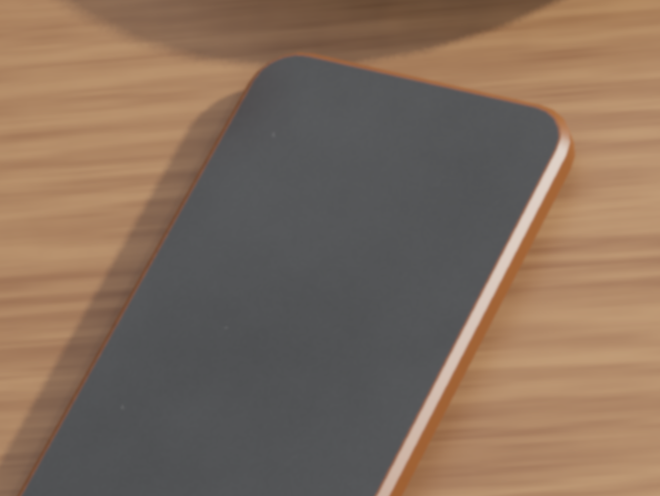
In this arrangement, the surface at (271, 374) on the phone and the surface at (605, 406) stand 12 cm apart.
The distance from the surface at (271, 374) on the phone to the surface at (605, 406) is 12 cm.
